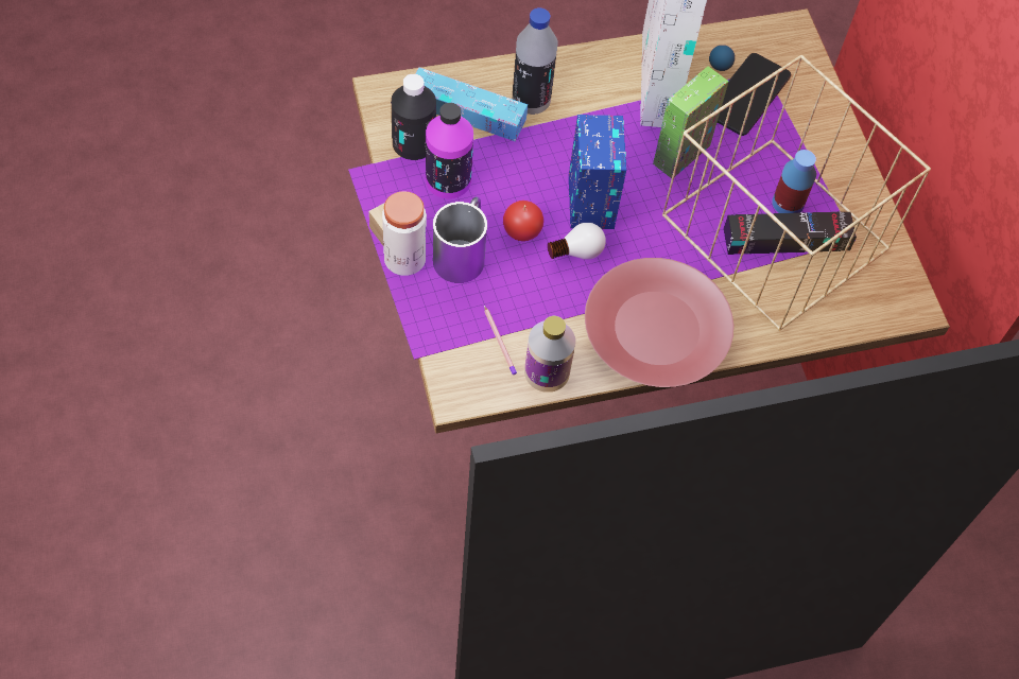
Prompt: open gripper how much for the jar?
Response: 0.06 meters

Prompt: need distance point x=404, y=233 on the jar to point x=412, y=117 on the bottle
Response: 0.21 meters

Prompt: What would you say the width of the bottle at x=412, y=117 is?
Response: 0.06 meters

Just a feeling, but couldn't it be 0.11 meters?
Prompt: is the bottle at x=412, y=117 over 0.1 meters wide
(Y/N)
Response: N

